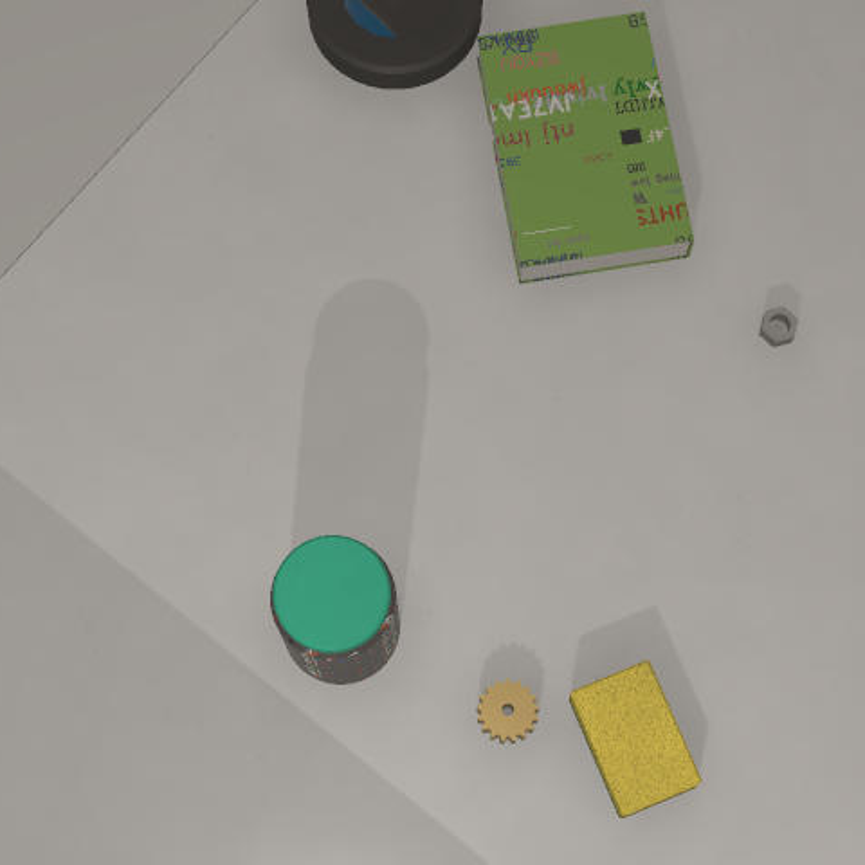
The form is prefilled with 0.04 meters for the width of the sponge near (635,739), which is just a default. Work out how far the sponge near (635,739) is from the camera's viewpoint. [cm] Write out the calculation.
Physical span ≈ 6.3 cm
Edge pixels: (593, 756), (674, 721)
Apparent span = √((674 - 593)² + (756 - 721)²) = 88 px
Focal length ≈ 1960 px
Distance = focal length × physical span / apparent span = 1960 × 6.3 / 88 = 140.3 cm
